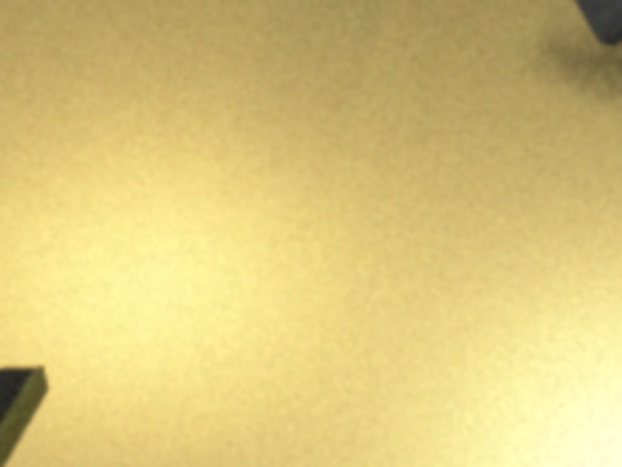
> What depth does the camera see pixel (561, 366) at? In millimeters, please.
~269 millimeters
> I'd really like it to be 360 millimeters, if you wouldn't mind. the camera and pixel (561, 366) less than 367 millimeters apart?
Yep
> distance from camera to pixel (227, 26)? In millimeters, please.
~335 millimeters
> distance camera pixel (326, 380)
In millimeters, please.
~312 millimeters
